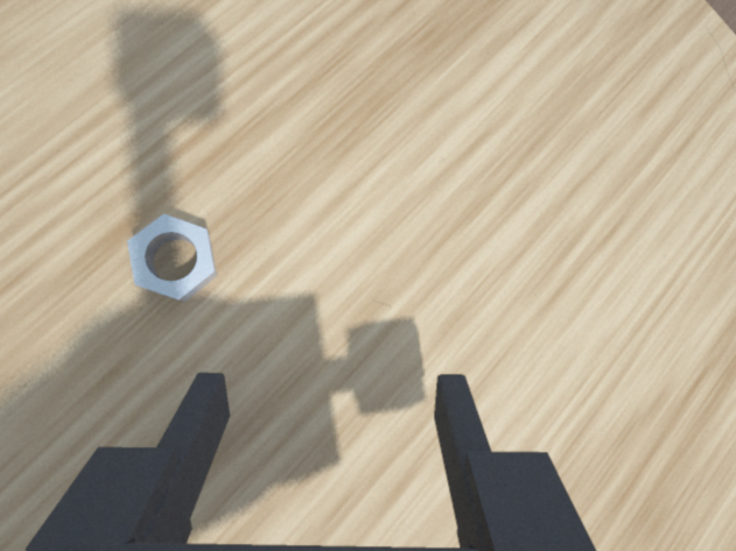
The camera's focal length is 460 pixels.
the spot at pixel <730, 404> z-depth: 0.216 meters
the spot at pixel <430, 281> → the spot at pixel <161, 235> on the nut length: 0.103 meters
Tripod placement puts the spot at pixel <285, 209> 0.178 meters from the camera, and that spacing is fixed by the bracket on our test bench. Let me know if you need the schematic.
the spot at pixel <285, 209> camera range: 0.178 meters
